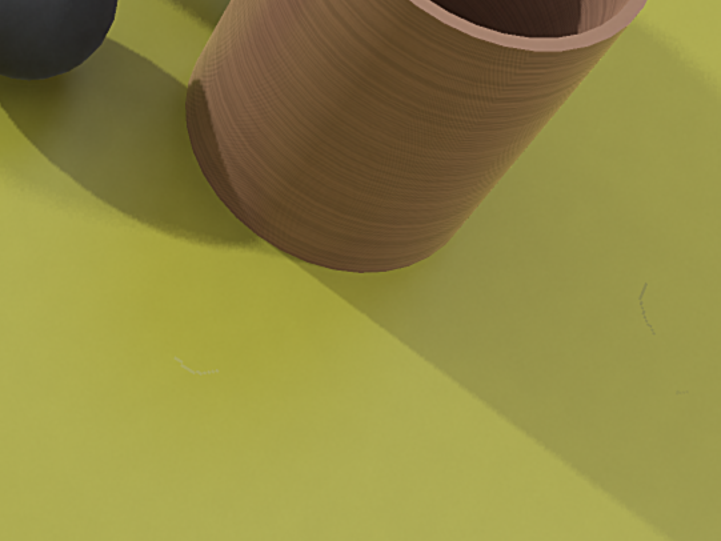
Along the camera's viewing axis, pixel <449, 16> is 16.1 inches out.
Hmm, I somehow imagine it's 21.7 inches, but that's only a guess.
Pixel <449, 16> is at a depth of 16.1 inches.
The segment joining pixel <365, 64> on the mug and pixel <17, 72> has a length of 3.2 inches.
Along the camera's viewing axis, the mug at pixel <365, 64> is 16.7 inches out.
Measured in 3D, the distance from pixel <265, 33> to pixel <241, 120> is 1 inch.
